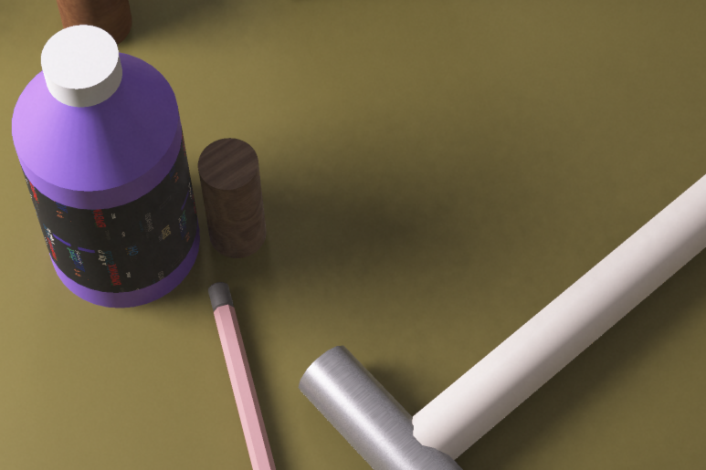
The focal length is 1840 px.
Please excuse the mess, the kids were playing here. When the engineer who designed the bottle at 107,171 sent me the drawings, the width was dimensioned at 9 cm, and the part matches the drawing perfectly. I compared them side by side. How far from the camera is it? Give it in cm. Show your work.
Actual size = 9.0 cm (from the question)
Edge pixels: (29, 189), (183, 142)
Size in pixels = sqrt((183 - 29)**2 + (189 - 142)**2) = 161 px
Distance = focal length * actual size / size in pixels = 1840 * 9.0 / 161 = 102.9 cm
